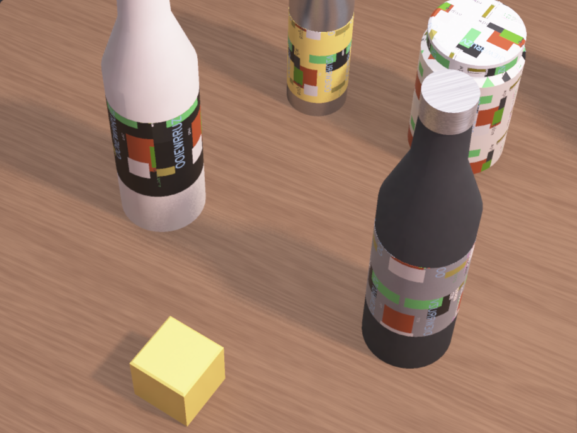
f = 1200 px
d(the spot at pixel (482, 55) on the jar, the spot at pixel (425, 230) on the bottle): 0.17m
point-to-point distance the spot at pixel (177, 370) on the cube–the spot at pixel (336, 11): 0.27m
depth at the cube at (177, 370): 0.73m
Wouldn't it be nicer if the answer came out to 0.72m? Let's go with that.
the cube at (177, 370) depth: 0.73m
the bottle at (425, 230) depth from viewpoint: 0.67m
